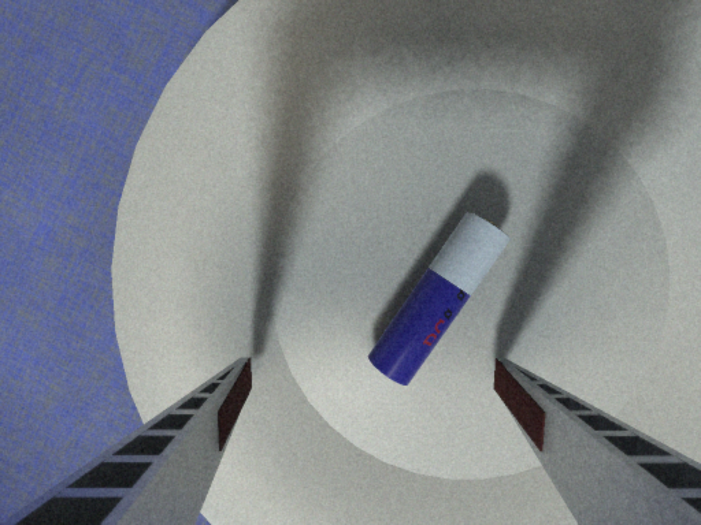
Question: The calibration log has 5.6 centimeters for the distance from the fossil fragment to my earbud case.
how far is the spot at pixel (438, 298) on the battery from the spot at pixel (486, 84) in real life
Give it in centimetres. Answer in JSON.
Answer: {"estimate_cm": 8.1}

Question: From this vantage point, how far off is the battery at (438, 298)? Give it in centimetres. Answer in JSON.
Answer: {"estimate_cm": 15.6}

